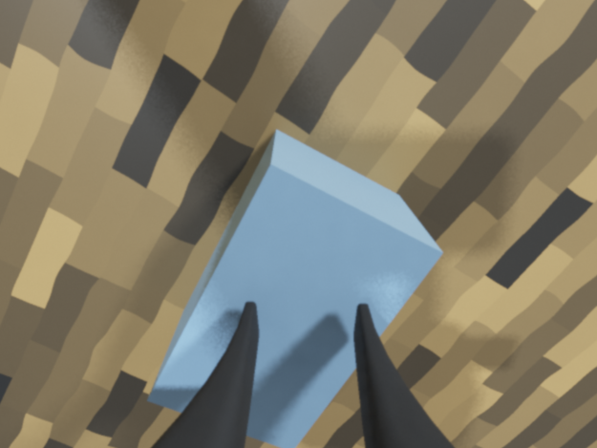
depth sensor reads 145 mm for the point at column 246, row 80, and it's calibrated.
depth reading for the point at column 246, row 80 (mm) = 145
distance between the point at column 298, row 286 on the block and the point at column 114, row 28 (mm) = 108
